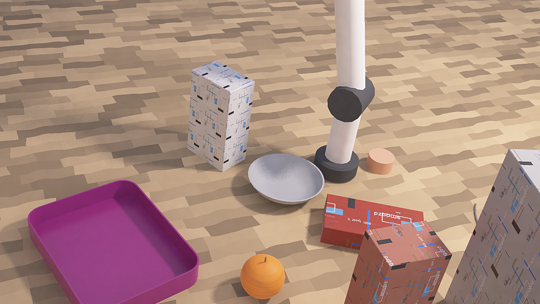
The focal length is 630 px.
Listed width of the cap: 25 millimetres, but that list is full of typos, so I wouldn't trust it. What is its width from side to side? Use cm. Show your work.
Depth ≈ 122.0 cm
Endpoints: (368, 157), (393, 165)
Apparent size = √((393 - 368)² + (165 - 157)²) = 26 px
True size = depth × apparent size / focal length = 122.0 × 26 / 630 = 5.0 cm
